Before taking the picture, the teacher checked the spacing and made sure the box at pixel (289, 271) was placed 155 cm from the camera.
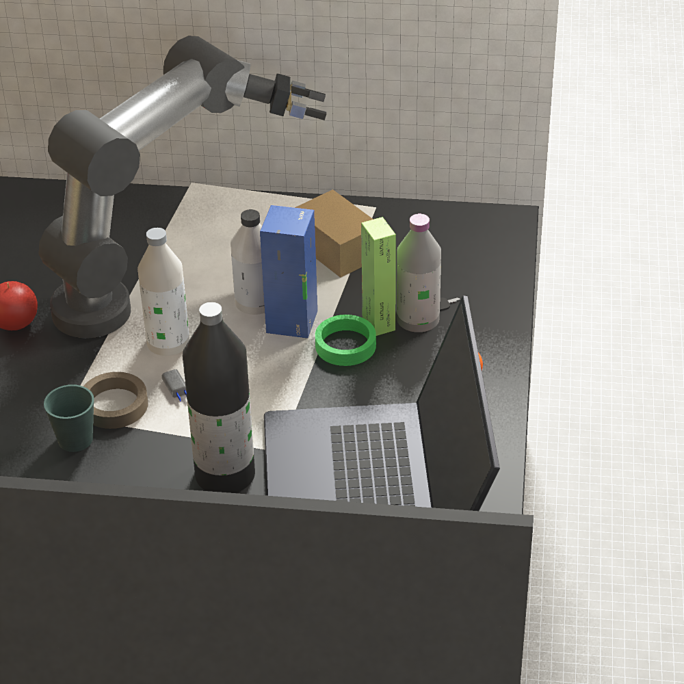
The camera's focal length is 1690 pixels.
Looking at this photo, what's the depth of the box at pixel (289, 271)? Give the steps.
Distance: about 155.0 cm (given)
There's nothing to calculate: the depth is 155.0 cm.
